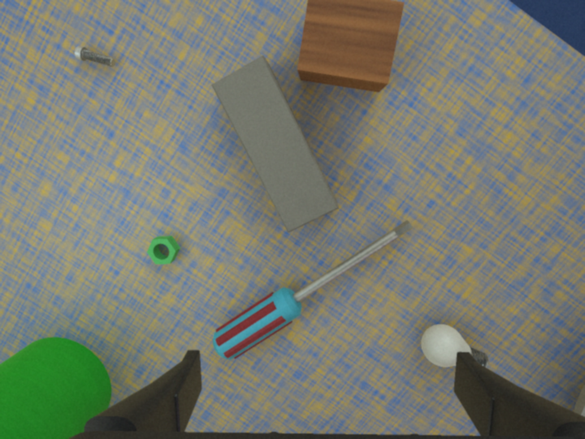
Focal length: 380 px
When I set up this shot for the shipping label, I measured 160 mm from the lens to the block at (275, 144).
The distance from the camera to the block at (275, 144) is 160 mm.
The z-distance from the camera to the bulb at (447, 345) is 174 mm.
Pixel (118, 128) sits 185 mm from the camera.
